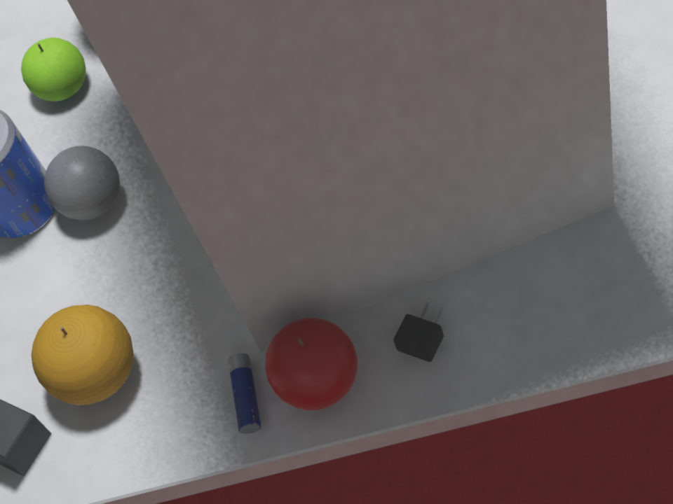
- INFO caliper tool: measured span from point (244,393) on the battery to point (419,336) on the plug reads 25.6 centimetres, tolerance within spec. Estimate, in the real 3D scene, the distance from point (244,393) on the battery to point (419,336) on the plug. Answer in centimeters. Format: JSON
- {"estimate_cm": 25.6}
